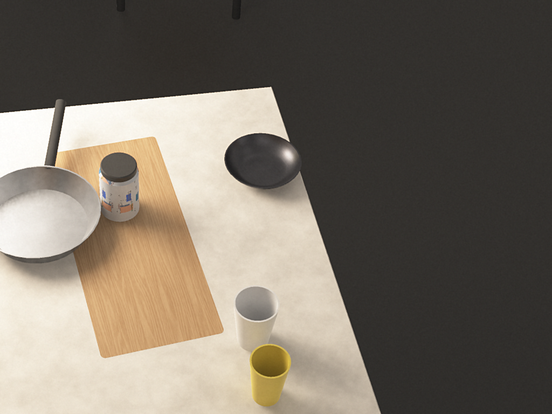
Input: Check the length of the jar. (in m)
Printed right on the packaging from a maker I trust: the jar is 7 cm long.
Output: 0.07
